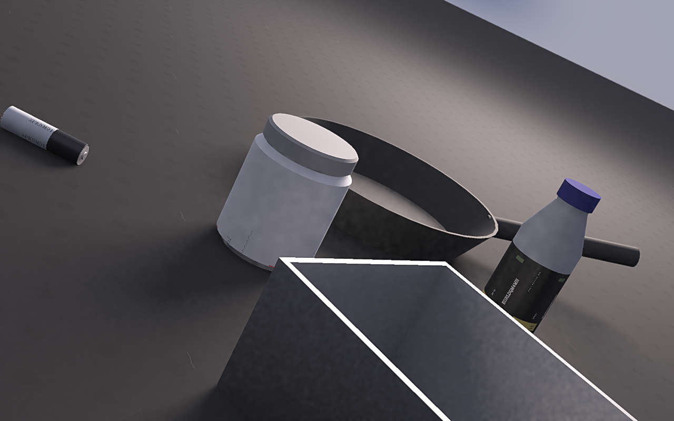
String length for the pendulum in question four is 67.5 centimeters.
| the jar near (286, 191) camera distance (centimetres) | 59.3 |
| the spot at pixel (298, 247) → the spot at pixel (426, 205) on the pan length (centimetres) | 34.2 |
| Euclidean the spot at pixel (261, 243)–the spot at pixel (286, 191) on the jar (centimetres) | 4.4 |
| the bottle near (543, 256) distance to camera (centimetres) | 62 |
